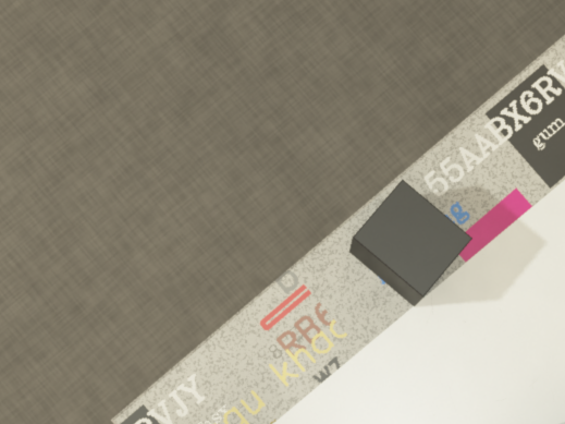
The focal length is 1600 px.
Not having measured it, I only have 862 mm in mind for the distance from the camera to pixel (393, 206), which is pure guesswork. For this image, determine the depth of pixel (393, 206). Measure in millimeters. 1061 mm.
